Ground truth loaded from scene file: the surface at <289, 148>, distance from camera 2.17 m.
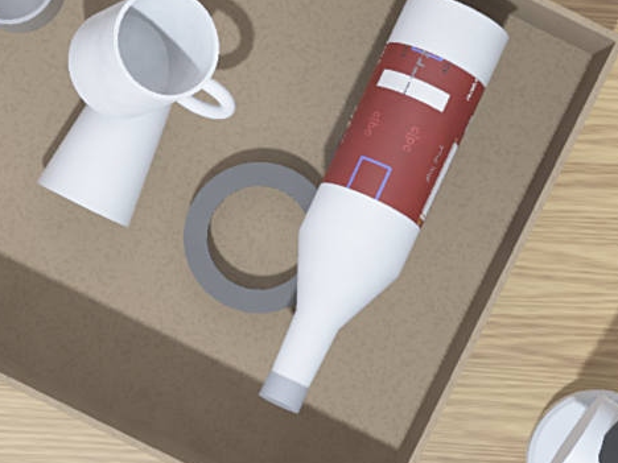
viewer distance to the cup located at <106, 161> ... 2.11 m.
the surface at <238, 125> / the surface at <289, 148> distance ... 0.04 m.
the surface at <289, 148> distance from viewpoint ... 2.17 m.
